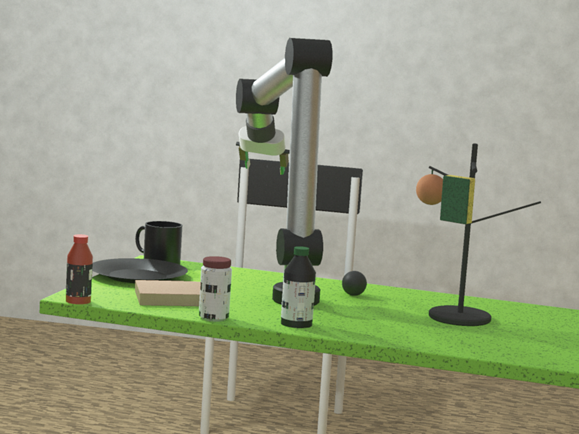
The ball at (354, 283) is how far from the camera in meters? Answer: About 3.04 metres from the camera.
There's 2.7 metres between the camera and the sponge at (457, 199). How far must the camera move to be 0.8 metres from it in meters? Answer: Going by the figure you gave, it's 1.9 metres.
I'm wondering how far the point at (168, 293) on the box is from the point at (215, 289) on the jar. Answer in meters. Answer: Straight line: 0.16 metres.
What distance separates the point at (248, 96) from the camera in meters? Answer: It's 3.07 metres away.
